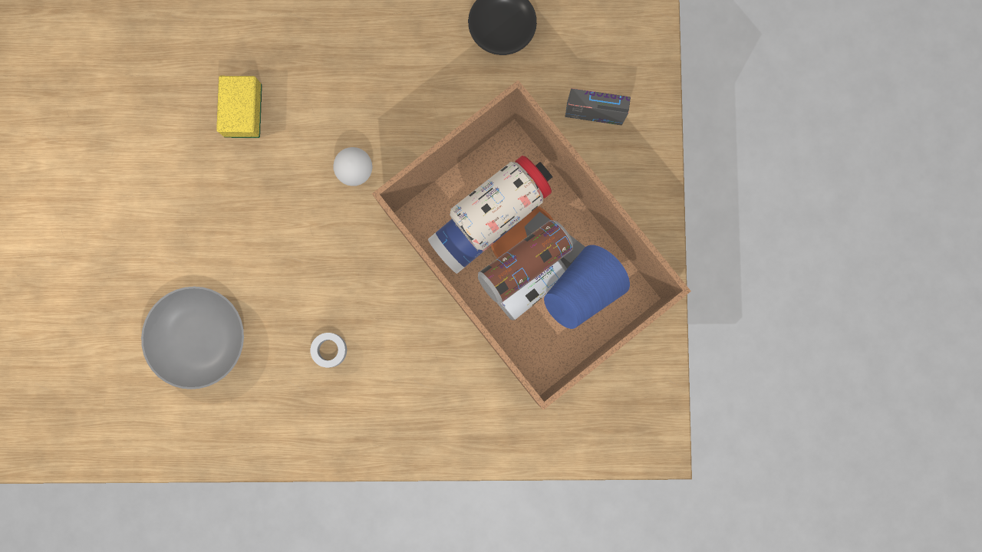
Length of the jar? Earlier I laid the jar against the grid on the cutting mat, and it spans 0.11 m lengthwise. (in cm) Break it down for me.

Physical size = 11.0 cm (given)
So the length is 11.0 cm.
